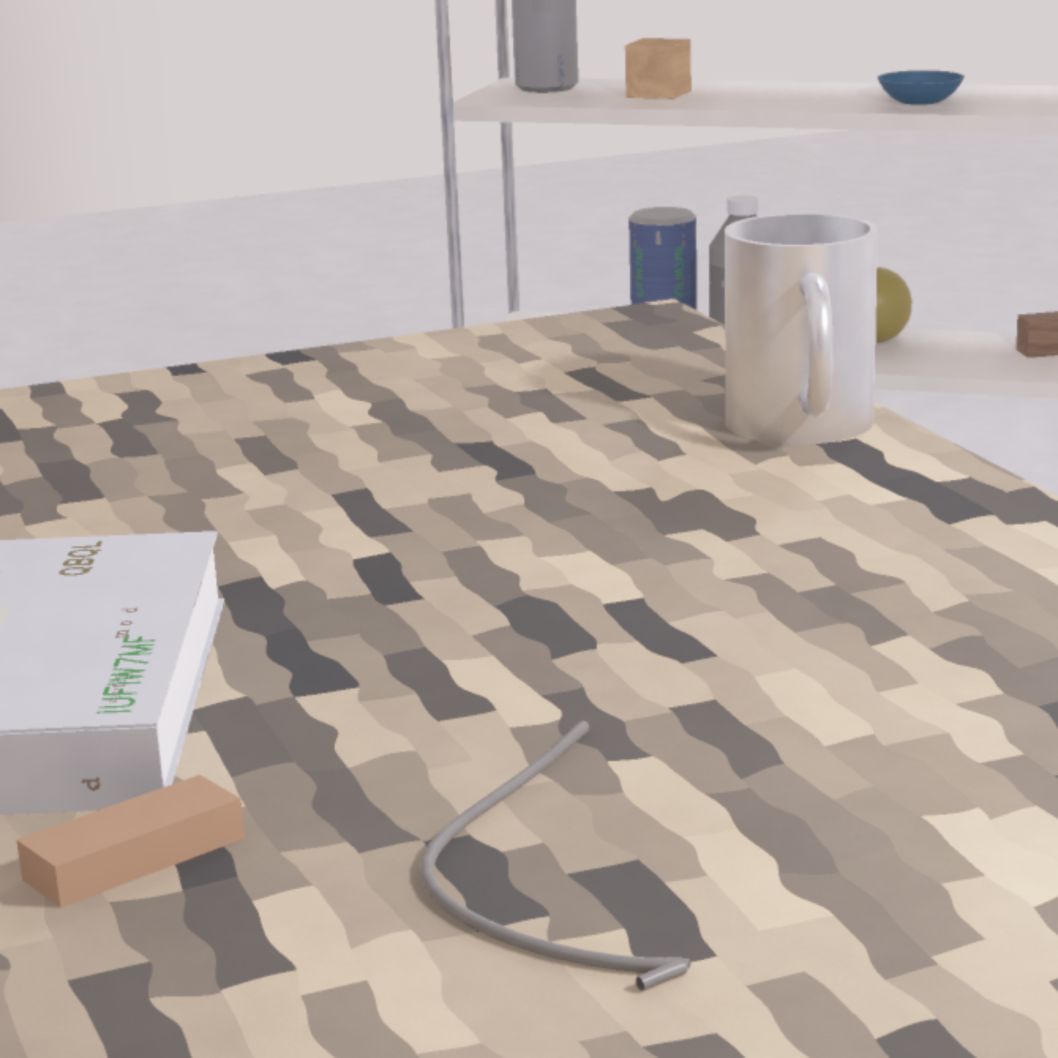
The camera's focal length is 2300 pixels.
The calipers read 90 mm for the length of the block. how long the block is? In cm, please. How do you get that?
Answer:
Real size ≈ 9.0 cm (your figure)
No estimate is needed, so the answer is 9.0 cm.
